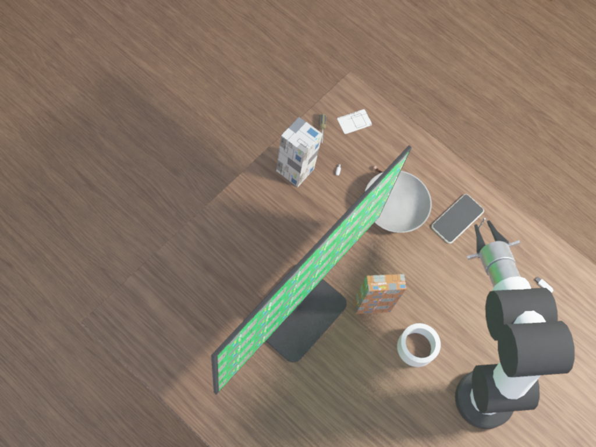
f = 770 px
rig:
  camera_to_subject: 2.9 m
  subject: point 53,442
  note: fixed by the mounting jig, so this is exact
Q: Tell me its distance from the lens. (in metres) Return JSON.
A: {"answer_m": 2.9}
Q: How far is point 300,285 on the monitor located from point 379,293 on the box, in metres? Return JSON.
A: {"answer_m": 0.3}
